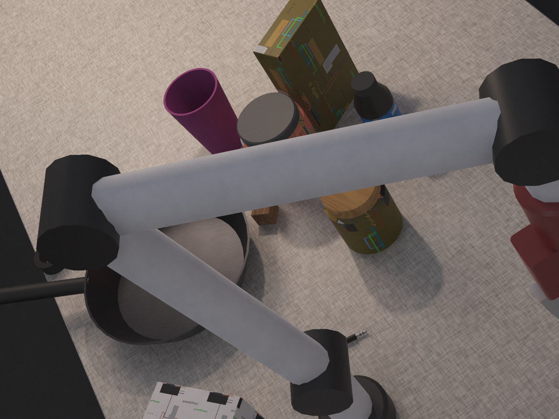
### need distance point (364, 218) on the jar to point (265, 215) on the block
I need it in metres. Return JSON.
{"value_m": 0.178}

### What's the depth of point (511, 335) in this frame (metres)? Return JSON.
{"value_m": 1.055}

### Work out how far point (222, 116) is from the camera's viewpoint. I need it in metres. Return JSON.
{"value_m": 1.314}

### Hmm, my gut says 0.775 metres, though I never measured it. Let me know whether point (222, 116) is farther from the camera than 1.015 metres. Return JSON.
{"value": true}

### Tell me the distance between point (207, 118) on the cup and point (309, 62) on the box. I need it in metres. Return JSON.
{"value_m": 0.159}

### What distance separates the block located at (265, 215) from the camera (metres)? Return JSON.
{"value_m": 1.257}

